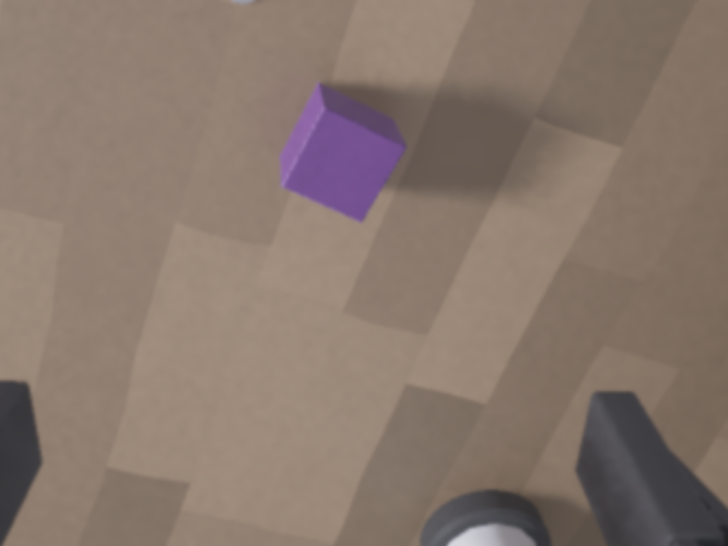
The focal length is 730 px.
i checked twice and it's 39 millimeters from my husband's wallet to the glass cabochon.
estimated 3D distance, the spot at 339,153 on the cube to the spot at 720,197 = 233 millimeters.
